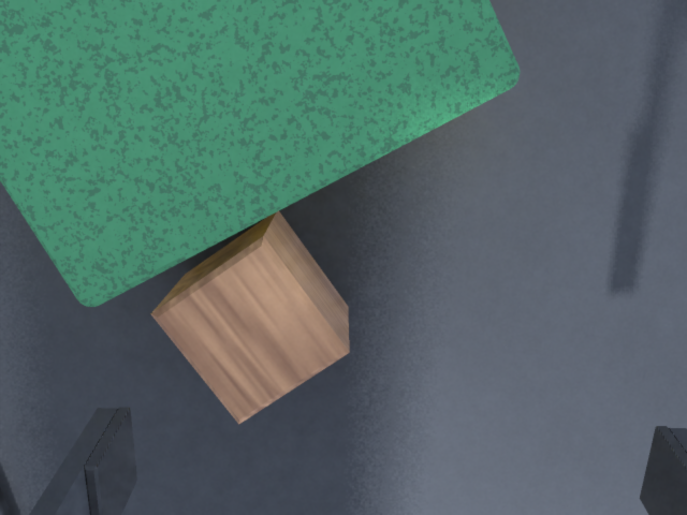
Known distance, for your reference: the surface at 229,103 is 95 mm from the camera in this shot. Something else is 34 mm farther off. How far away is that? 129 mm
